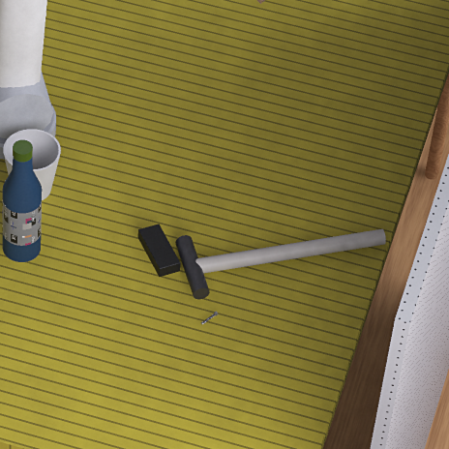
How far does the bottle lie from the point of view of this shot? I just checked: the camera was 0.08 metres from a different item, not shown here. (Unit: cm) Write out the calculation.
Real size ≈ 5.8 cm
Edge pixels: (3, 200), (41, 200)
Size in pixels = 41 - 3 = 38 px
Focal length ≈ 2510 px
Depth = focal length * real size / size in pixels = 2510 * 5.8 / 38 = 383.1 cm
